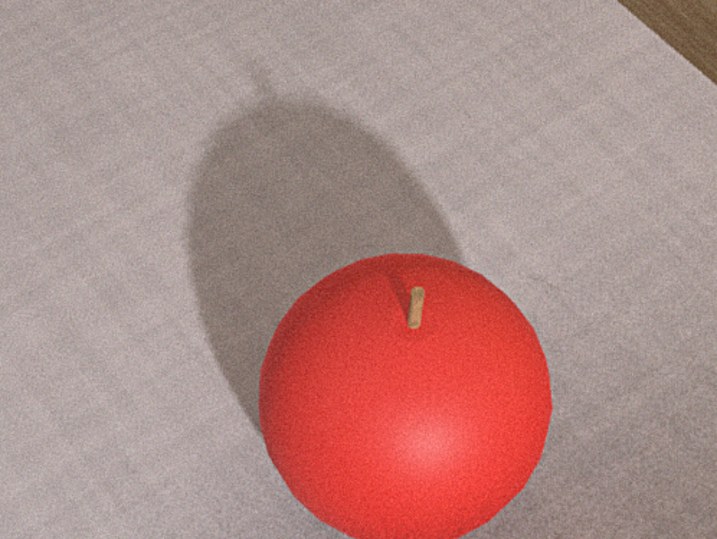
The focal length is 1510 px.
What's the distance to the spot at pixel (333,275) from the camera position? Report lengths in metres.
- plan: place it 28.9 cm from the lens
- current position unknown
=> Around 0.303 m.
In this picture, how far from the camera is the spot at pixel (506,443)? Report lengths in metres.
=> It's about 0.286 m away.
